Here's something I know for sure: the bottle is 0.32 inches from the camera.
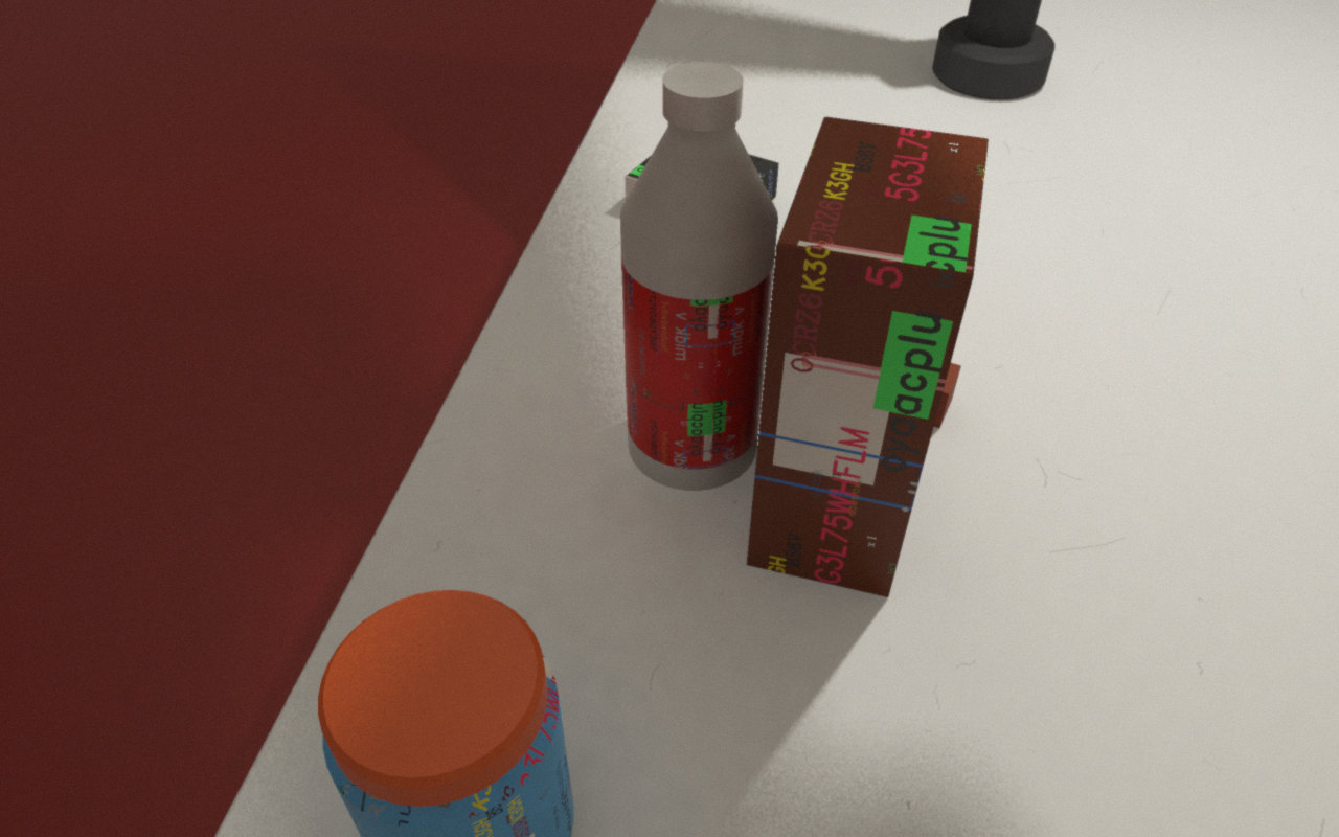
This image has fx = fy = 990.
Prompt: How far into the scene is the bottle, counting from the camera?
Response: Roughly 15.4 inches. The 0.32 inches figure must have the wrong number or unit.

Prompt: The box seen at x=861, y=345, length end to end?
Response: Maybe 7.5 inches.

